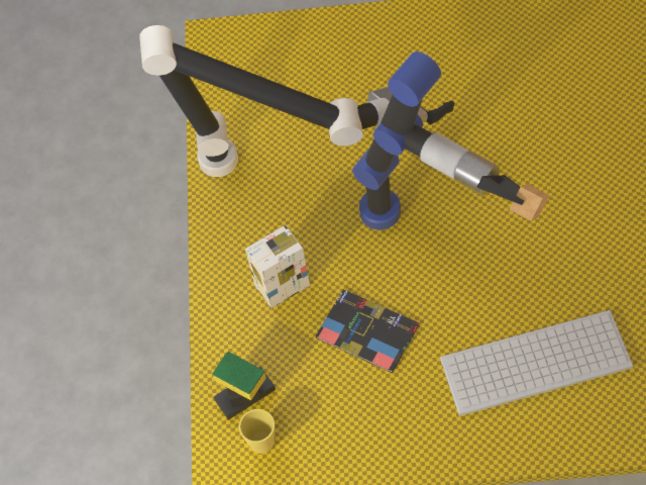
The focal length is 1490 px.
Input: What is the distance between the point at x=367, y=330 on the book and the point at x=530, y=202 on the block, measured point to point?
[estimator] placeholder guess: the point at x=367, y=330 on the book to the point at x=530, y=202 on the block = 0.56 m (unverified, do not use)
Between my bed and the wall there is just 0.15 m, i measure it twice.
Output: ~0.51 m
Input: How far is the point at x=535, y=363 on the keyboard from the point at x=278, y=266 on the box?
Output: My estimate is 0.55 m.
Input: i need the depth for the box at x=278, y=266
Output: 2.96 m or so.
